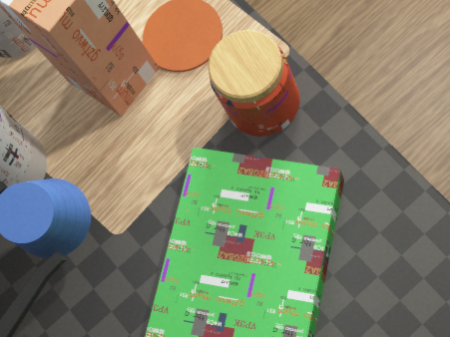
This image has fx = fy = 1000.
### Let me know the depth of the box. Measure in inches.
around 34.5 inches

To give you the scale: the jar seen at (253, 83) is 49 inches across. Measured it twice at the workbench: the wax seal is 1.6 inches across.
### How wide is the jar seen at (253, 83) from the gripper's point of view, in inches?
Roughly 2.8 inches. The 49 inches figure must have the wrong number or unit.

